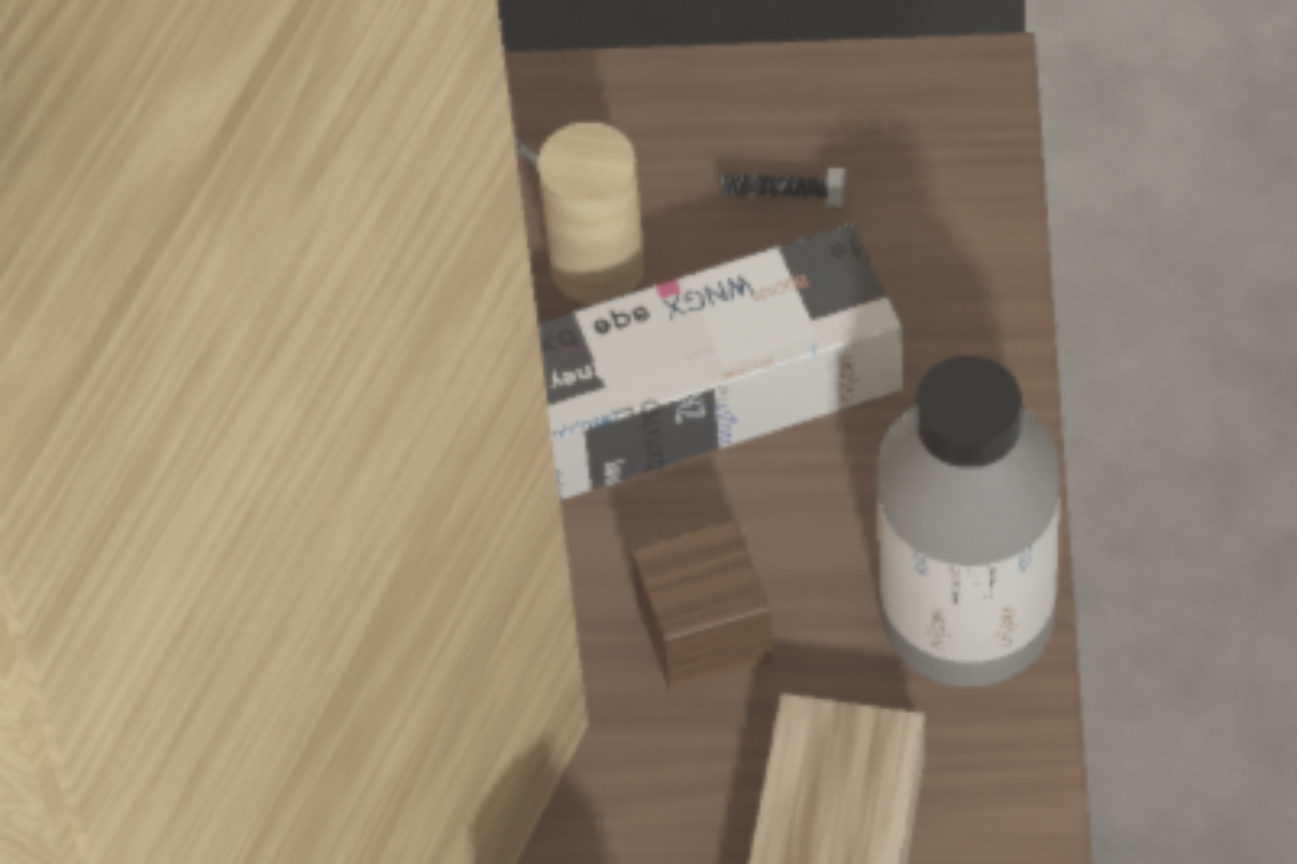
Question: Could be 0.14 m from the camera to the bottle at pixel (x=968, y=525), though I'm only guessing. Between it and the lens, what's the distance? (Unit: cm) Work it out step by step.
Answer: Physical size ≈ 5.0 cm
Endpoints: (881, 520), (1056, 520)
Apparent size = 1056 - 881 = 175 px
Focal length ≈ 4730 px
Depth = focal length · physical size / apparent size = 4730 · 5.0 / 175 = 135.1 cm
